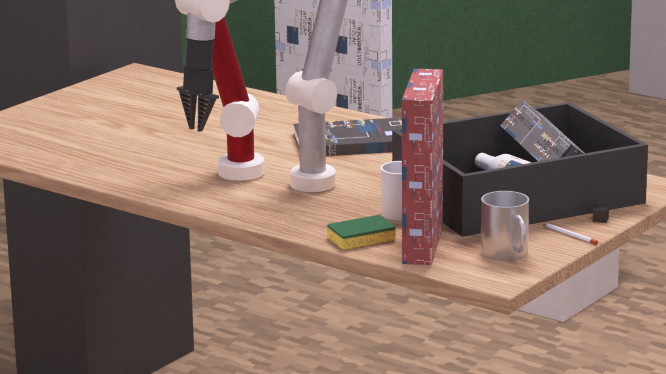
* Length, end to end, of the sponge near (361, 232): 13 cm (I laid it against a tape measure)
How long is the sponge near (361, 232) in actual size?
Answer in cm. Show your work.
Real span ≈ 13.0 cm (as stated)
There's nothing to calculate: the length is 13.0 cm.
